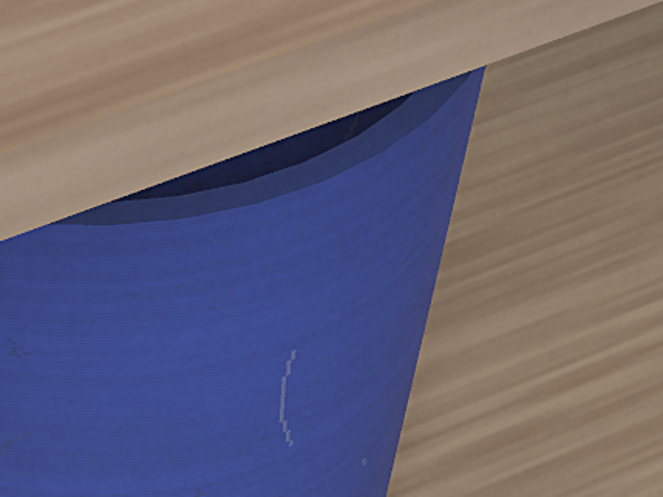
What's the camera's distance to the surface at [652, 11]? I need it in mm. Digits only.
473
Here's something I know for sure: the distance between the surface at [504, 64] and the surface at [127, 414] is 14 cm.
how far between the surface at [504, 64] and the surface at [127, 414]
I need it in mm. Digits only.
140
